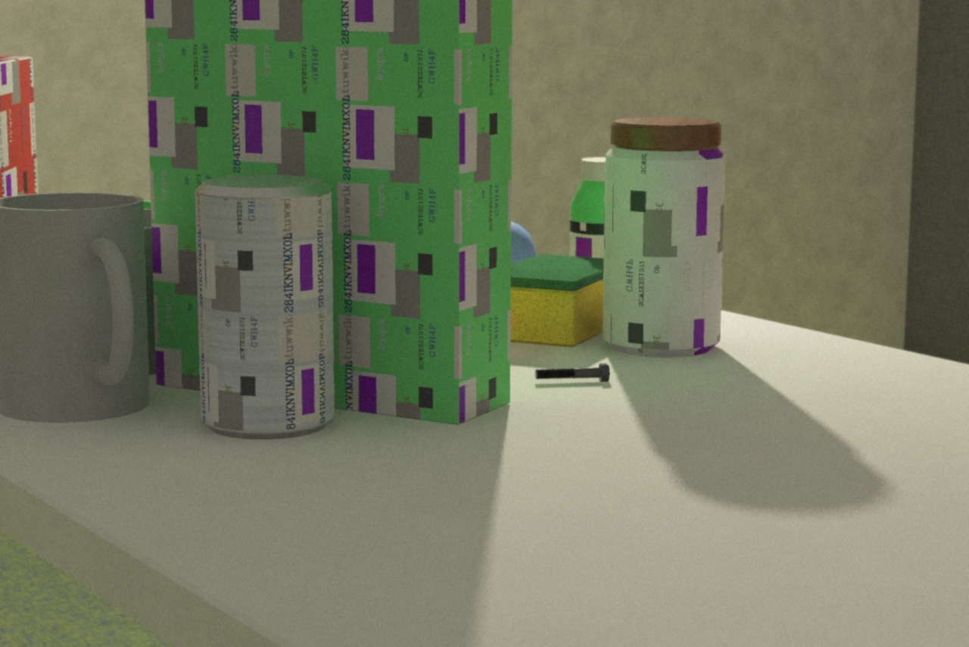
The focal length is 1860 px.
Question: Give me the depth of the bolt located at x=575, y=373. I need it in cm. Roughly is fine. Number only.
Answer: 102

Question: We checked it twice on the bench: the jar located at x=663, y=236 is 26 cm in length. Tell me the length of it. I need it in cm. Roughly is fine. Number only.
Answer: 26

